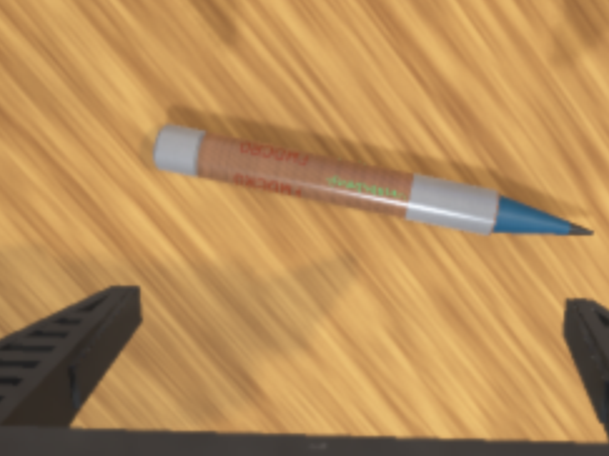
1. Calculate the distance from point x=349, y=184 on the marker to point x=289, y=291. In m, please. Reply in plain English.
Point x=349, y=184 on the marker and point x=289, y=291 are 0.042 m apart.
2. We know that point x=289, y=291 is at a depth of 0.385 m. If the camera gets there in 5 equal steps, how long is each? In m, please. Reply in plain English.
It works out to 0.077 m.
